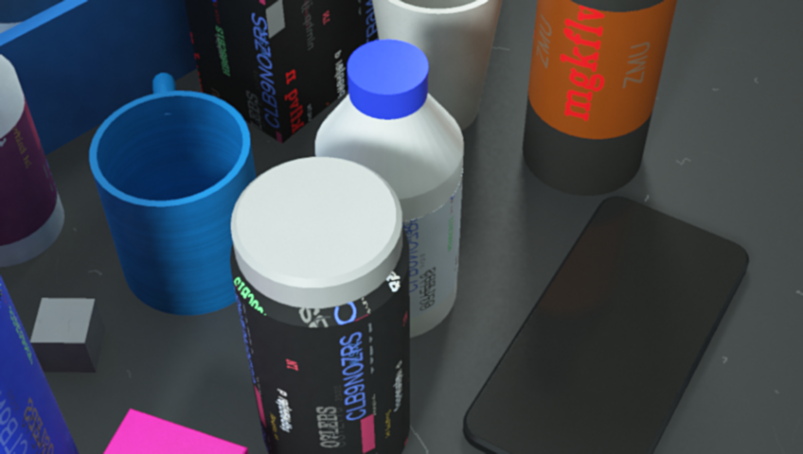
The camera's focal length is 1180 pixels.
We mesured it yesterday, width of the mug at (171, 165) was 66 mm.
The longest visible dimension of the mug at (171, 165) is 100 mm.
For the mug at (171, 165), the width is 66 mm.
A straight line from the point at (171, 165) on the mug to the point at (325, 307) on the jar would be 194 mm long.
